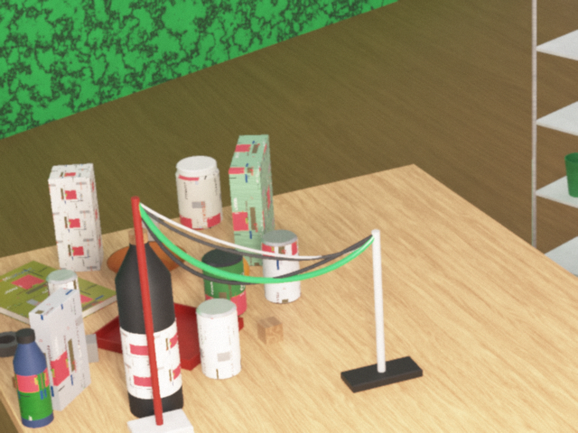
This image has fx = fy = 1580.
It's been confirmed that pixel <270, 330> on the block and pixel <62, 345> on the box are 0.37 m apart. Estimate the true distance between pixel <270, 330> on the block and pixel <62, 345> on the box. 0.37 m
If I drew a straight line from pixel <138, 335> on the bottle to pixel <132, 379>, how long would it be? About 0.09 m
